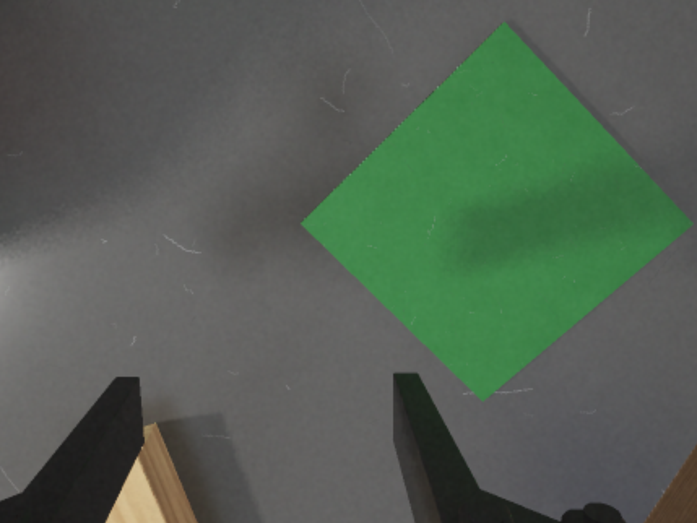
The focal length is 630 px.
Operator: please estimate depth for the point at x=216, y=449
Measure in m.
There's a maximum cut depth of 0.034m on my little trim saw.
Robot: 0.217
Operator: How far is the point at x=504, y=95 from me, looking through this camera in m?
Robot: 0.188
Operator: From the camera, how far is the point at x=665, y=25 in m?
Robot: 0.187
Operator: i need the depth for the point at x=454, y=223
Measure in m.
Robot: 0.197
